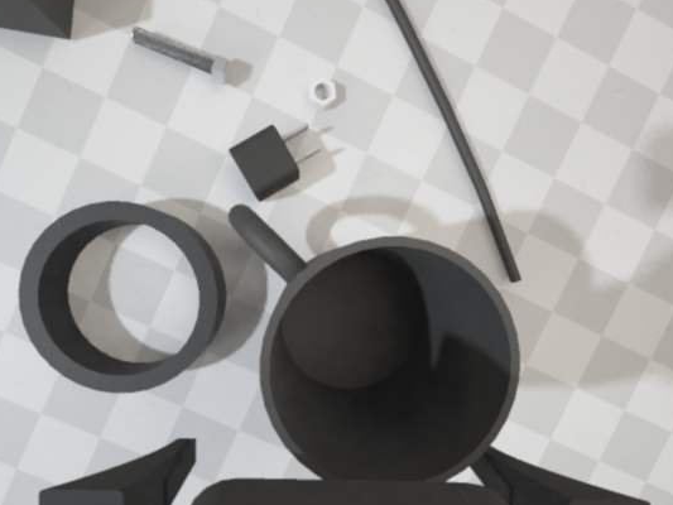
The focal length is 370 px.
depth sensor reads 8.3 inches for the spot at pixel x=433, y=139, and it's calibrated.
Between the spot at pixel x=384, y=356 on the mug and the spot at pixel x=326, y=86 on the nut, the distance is 5.7 inches.
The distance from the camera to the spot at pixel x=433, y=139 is 8.3 inches.
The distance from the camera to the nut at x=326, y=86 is 7.9 inches.
